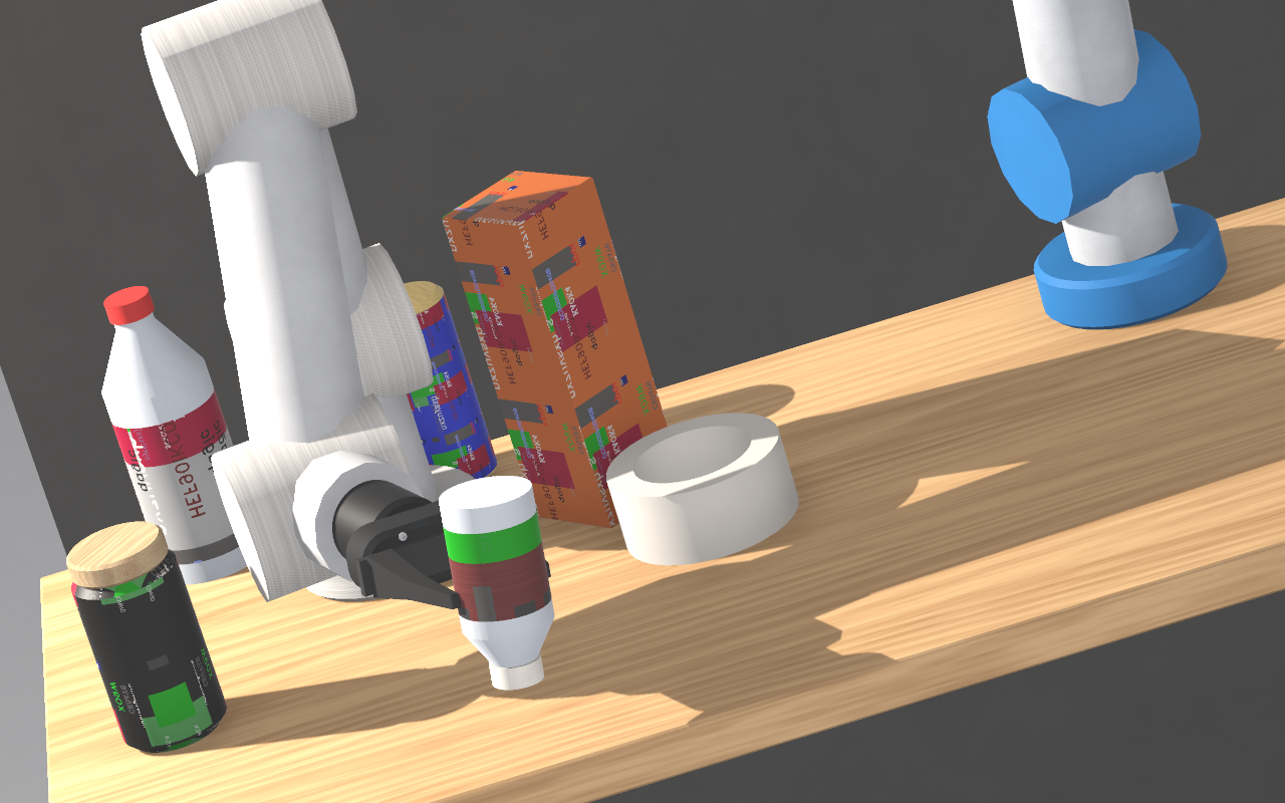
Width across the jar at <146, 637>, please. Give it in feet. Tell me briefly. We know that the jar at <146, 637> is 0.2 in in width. About 0.2 ft, going by the photo. Is 0.2 in a typo?
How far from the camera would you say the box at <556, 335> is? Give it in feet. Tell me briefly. Roughly 11.1 ft from the viewpoint.
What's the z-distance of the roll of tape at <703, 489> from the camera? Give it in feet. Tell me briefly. Somewhere near 10.9 ft.
